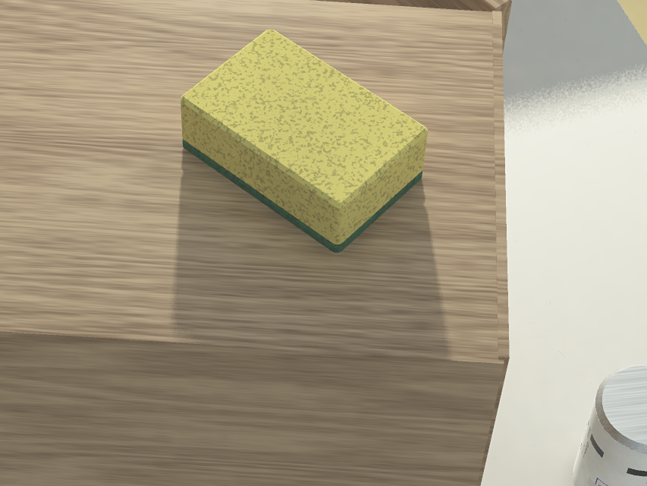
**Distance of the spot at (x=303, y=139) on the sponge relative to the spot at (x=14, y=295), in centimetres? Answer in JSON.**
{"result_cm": 16.6}

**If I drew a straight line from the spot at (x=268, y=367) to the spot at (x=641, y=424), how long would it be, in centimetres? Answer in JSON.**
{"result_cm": 41.3}

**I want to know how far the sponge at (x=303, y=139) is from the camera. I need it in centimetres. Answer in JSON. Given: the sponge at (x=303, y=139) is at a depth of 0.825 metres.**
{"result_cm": 82.5}

